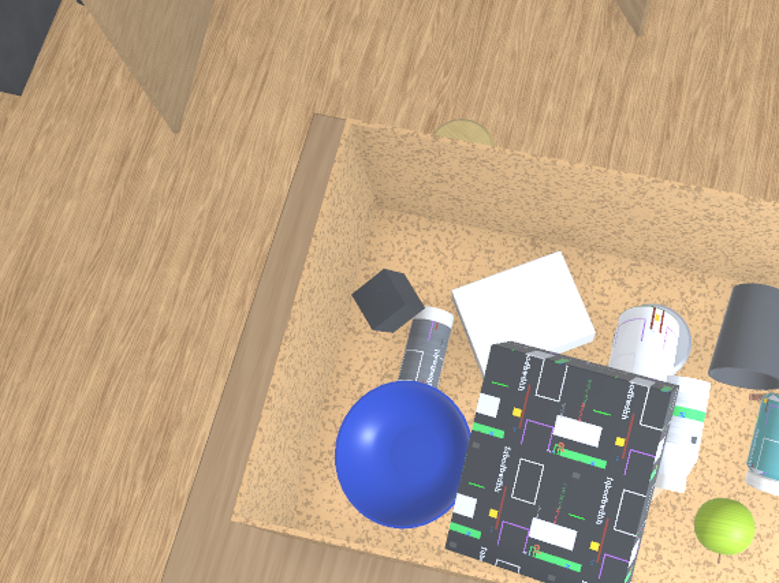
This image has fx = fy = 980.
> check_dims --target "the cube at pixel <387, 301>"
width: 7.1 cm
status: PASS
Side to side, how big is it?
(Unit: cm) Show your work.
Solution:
Physical span ≈ 7.1 cm (your figure)
Answer: 7.1 cm
